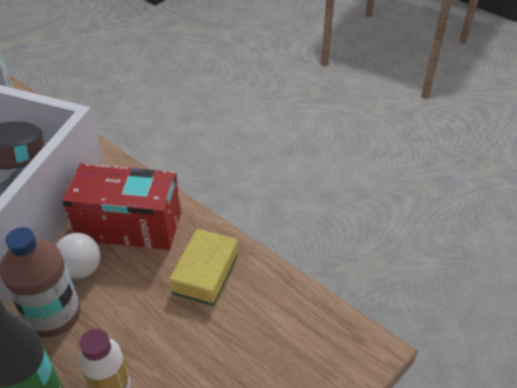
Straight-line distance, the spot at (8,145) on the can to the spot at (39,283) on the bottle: 205 millimeters.
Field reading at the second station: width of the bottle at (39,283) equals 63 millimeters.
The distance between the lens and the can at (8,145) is 767 millimeters.
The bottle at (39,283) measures 63 millimeters across.
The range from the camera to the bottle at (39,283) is 668 millimeters.
